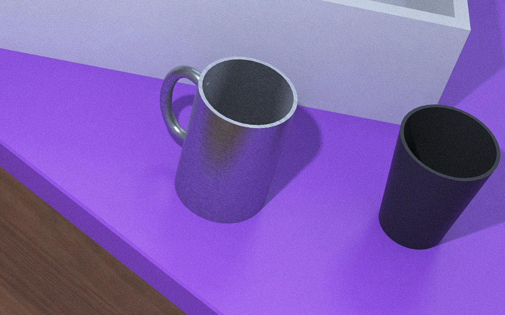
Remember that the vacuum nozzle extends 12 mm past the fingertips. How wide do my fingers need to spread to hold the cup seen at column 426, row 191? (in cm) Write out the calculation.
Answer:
Depth ≈ 91.8 cm
Opposite edges: (395, 149), (468, 204)
Size in the image = √((468 - 395)² + (204 - 149)²) = 91 px
Focal length ≈ 1180 px
Physical size = depth · size in the image / focal length = 91.8 · 91 / 1180 = 7.1 cm
